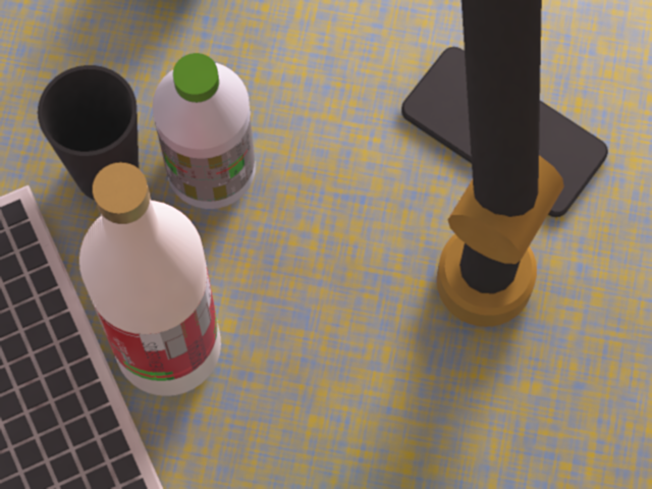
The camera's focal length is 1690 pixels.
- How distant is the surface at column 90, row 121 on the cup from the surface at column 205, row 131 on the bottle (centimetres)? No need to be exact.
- 13cm
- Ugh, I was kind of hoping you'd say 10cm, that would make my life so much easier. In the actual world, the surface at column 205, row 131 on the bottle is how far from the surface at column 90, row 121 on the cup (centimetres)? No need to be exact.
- Looks like 13cm.
